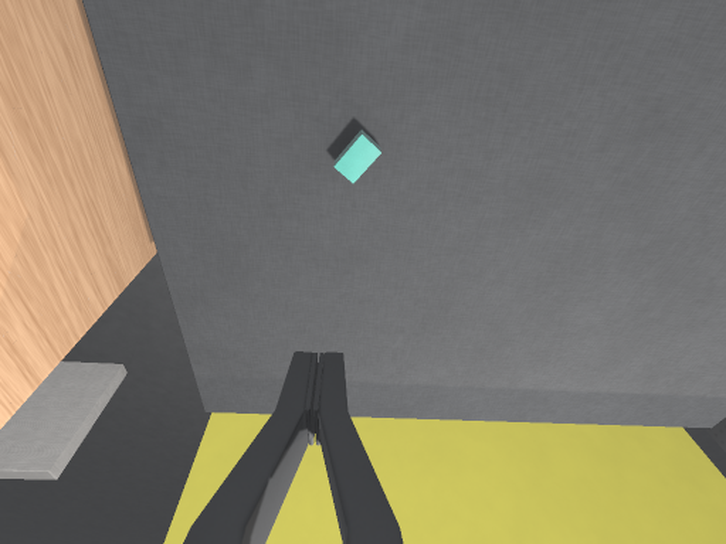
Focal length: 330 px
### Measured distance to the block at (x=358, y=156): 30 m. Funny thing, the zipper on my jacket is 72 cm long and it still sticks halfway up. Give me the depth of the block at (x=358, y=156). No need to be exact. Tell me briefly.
It looks closer to 30 cm, so I'd double-check that 30 m.

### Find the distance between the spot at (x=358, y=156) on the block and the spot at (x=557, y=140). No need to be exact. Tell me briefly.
Around 19 cm.

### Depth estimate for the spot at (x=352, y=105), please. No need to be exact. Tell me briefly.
Its depth is about 29 cm.

